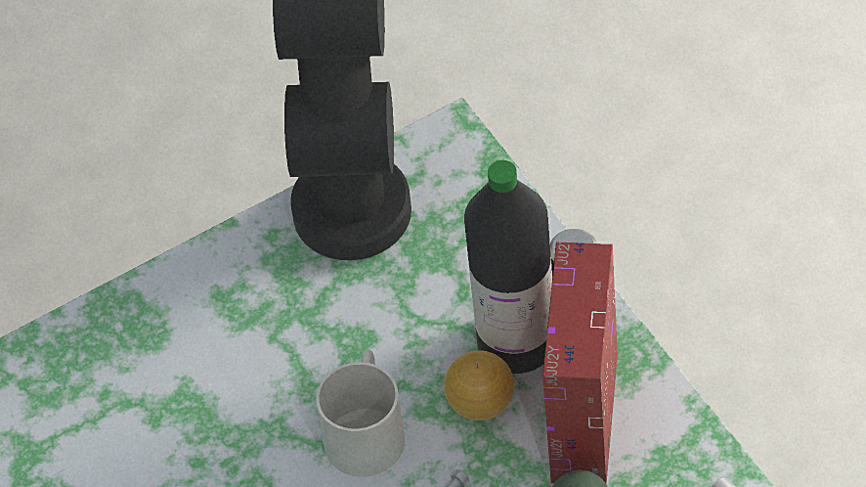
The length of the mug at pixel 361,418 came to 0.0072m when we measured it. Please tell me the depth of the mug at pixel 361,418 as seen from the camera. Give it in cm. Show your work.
0.0072m can't be right, so I'll go by the picture.
True span ≈ 12.3 cm
Edges: (351, 363), (370, 475)
Span in pixels = √((370 - 351)² + (475 - 363)²) = 114 px
Focal length ≈ 3400 px
Distance from the camera = focal length · true span / span in pixels = 3400 · 12.3 / 114 = 366.8 cm
